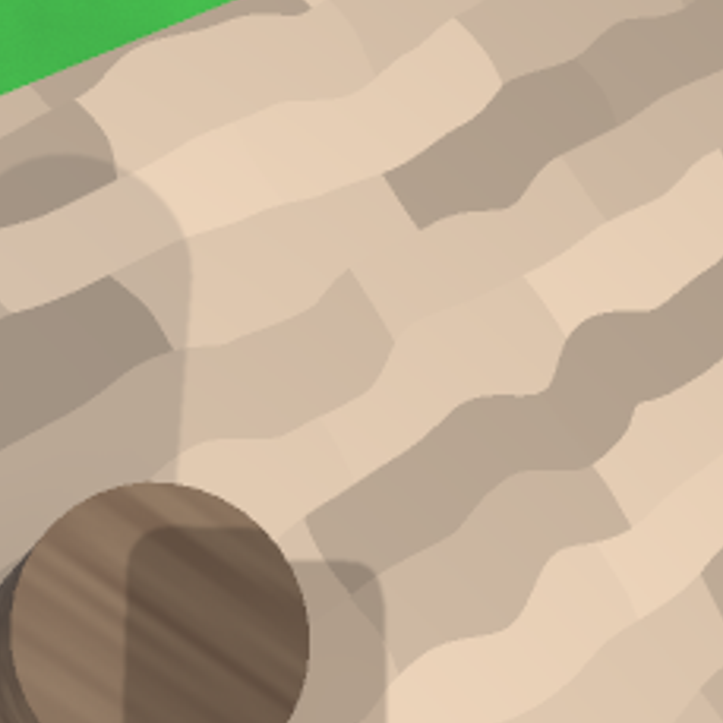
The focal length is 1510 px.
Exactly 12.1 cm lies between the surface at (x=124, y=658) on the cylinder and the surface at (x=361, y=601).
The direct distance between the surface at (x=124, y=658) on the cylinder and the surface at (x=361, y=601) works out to 12.1 cm.
